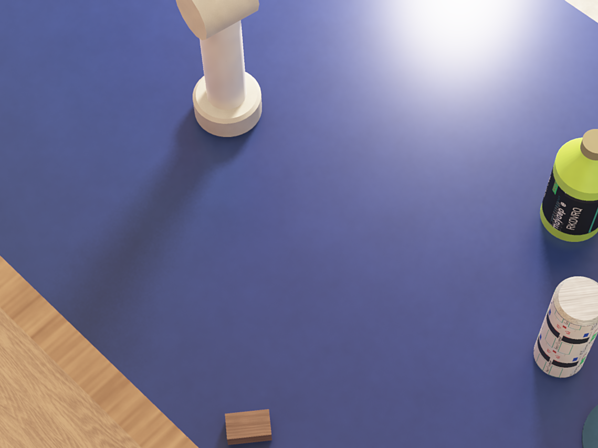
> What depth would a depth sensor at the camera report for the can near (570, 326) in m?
about 1.184 m
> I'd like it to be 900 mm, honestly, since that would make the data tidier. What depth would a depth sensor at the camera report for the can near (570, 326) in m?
about 1.184 m
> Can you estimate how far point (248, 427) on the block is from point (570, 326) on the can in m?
about 0.335 m
